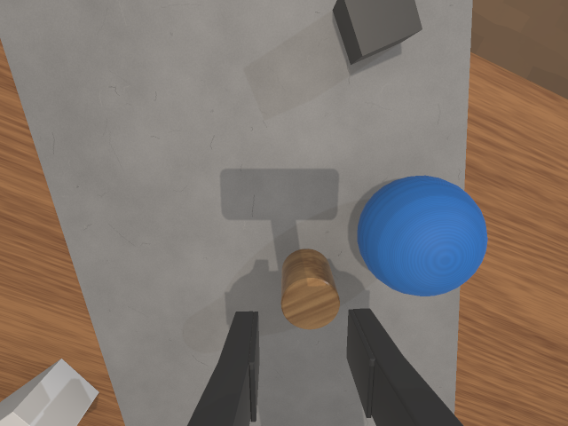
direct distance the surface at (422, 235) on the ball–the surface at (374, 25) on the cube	10 cm
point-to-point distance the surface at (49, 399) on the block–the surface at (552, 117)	38 cm
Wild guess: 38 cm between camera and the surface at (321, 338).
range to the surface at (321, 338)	24 cm
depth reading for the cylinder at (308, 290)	18 cm
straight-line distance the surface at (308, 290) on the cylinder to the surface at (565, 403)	25 cm
